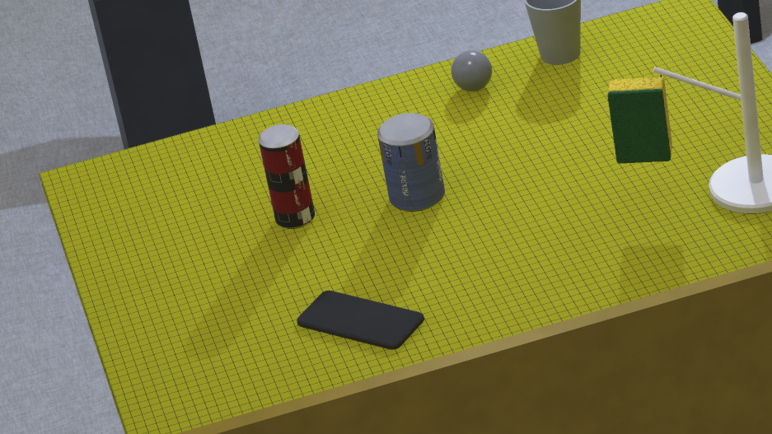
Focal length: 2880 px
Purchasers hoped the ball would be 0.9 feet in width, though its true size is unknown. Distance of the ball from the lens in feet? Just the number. 12.9
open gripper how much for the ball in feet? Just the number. 0.2
